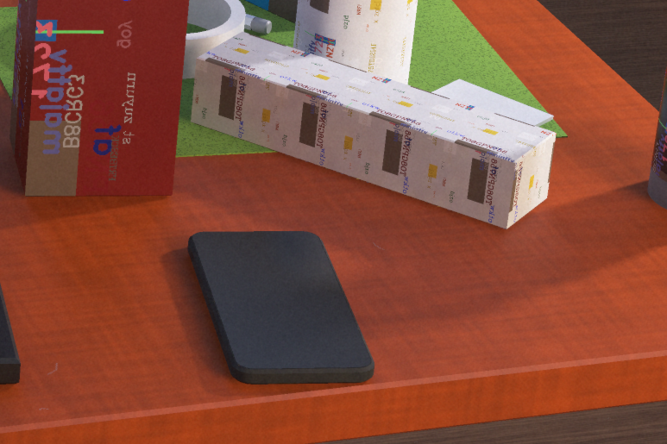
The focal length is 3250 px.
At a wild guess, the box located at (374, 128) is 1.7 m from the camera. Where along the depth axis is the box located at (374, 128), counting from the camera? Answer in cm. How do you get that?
True size ≈ 20.1 cm
Edge pixels: (195, 72), (548, 186)
Size in the image = √((548 − 195)² + (186 − 72)²) = 371 px
Depth = focal length × true size ÷ size in the image = 3250 × 20.1 ÷ 371 = 176.1 cm
